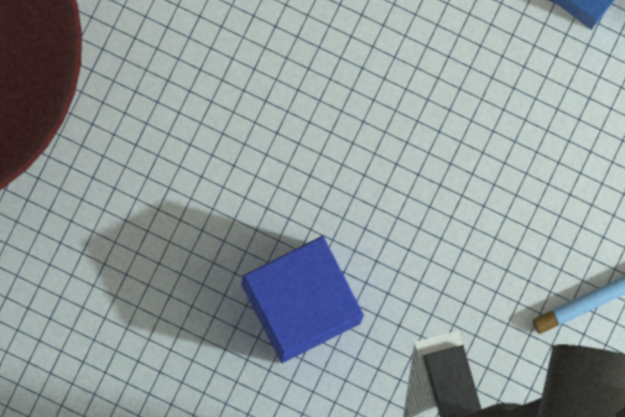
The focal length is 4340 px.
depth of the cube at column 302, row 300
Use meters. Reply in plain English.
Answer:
The camera sees the cube at column 302, row 300 at a depth of 2.43 metres.
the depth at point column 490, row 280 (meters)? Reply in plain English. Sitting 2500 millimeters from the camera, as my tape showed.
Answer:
The range from the camera to point column 490, row 280 is 2.5 metres.
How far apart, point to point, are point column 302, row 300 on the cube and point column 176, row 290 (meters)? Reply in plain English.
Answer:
From point column 302, row 300 on the cube to point column 176, row 290 it is 0.09 metres.
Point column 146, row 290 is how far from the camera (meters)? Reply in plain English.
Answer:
Point column 146, row 290 is at a depth of 2.49 metres.
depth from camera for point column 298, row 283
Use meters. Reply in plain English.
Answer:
The camera is separated from point column 298, row 283 by 2.44 metres.
